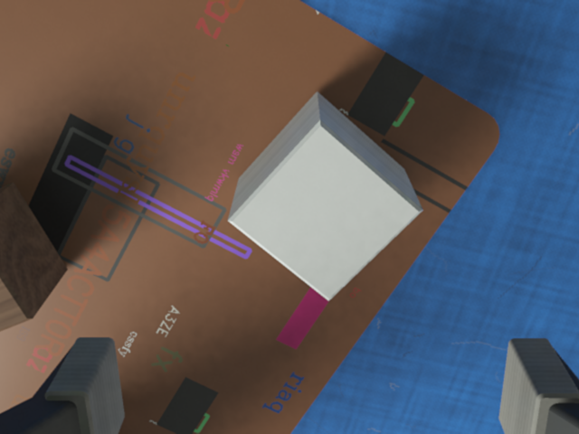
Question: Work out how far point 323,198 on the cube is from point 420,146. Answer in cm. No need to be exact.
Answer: 6cm.

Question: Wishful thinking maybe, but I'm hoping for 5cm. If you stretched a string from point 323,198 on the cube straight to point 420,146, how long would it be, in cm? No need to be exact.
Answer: 6cm.

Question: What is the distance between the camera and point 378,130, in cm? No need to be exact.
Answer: 24cm.

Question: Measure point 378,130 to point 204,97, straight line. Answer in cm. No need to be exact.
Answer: 6cm.

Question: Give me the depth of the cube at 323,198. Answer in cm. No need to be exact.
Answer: 21cm.

